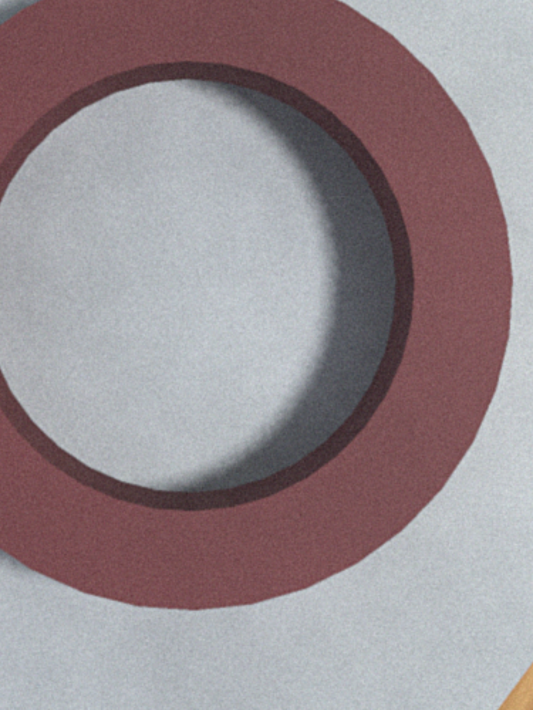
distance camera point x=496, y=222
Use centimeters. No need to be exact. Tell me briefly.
Close to 27 cm.

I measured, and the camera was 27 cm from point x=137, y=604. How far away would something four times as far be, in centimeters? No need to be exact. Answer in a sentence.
That would be 108 cm.

